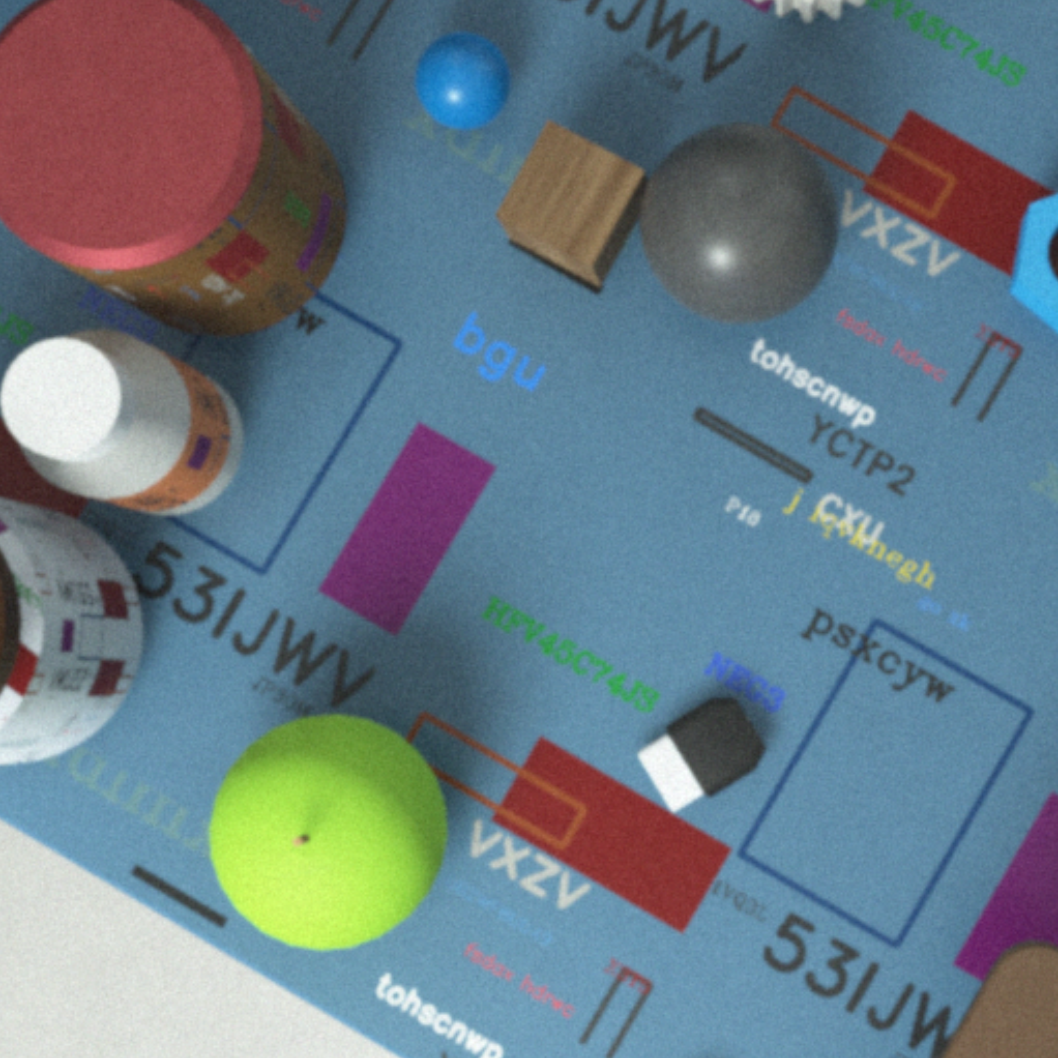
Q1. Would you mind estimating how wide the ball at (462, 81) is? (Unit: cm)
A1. about 2.7 centimetres

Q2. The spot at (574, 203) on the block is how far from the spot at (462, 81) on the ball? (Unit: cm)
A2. about 4.9 centimetres

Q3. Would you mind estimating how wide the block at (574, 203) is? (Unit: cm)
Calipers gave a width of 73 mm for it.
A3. 7.3 centimetres

